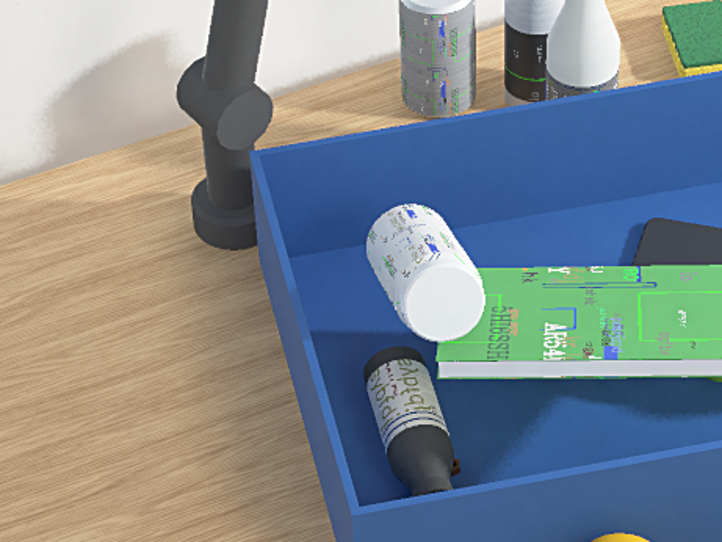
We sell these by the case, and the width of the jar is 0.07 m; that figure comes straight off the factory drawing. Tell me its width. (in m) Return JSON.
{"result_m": 0.07}

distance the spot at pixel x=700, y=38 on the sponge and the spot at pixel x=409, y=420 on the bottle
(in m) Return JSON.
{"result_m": 0.59}

